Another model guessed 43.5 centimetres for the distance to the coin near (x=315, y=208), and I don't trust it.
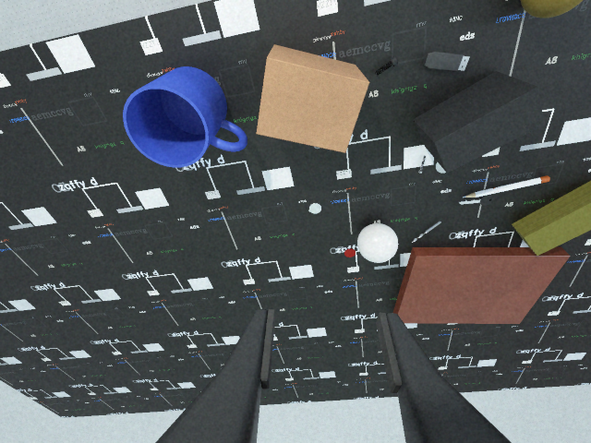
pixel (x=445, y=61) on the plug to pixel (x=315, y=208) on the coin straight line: 24.6 centimetres
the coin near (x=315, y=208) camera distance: 46.1 centimetres
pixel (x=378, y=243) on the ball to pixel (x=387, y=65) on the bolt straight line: 23.1 centimetres
